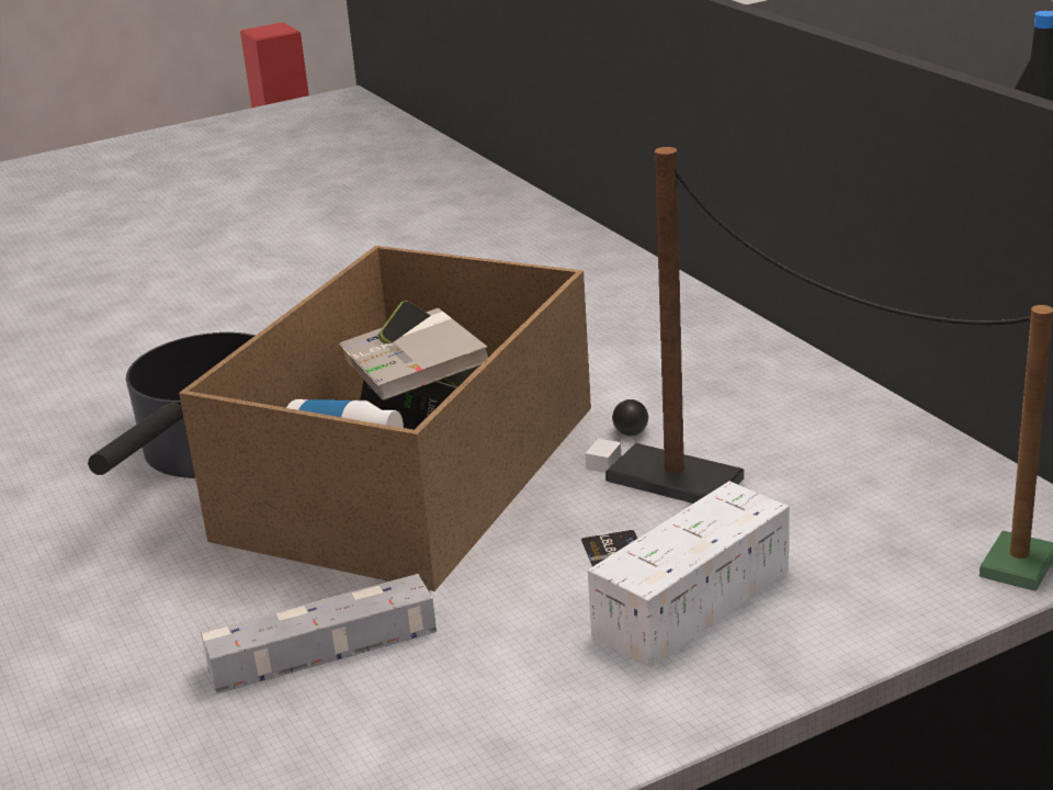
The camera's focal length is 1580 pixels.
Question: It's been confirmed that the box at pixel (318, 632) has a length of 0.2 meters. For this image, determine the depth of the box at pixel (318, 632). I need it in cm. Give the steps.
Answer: Physical size = 20.0 cm, as given
Edge pixels: (206, 663), (433, 601)
Apparent size = sqrt((433 - 206)^2 + (663 - 601)^2) = 235 px
Distance = focal length * physical size / apparent size = 1580 * 20.0 / 235 = 134.5 cm
